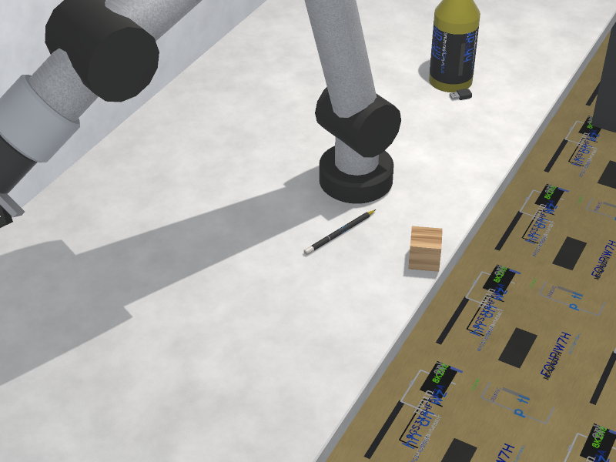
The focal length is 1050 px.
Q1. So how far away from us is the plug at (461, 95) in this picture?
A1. Maybe 1.58 metres.

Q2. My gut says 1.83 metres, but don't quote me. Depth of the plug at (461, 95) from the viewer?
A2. Approximately 1.58 metres.

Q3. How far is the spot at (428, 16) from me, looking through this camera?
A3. 1.77 metres from the camera.

